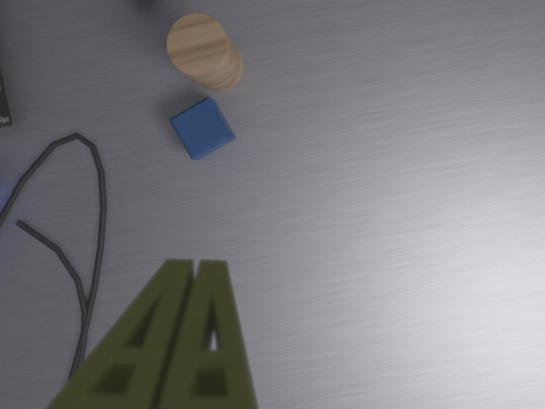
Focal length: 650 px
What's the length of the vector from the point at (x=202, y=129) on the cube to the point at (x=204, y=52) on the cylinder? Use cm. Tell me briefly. Somewhere around 5.6 centimeters.
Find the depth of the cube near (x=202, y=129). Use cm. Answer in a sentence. I'd say 34 centimeters.
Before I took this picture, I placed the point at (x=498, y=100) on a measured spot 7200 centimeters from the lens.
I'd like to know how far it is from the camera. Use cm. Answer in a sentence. About 35.4 centimeters, going by the photo. Is 7200 centimeters a typo?
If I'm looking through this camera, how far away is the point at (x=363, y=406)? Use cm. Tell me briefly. Roughly 37 centimeters from the viewpoint.
